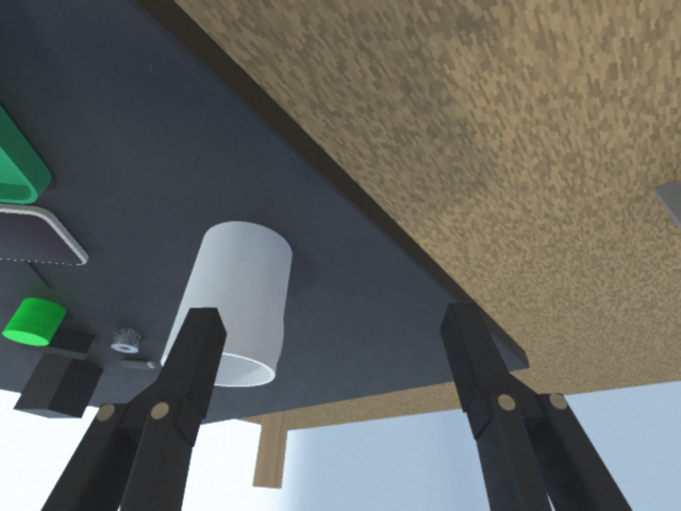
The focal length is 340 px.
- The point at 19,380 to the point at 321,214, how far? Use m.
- Straight line: 0.791m.
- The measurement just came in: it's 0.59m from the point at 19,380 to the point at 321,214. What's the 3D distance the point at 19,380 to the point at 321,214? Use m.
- From what you told me, 0.59m.
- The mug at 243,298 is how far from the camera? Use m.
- 0.175m.
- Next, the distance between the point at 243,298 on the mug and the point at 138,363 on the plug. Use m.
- 0.314m
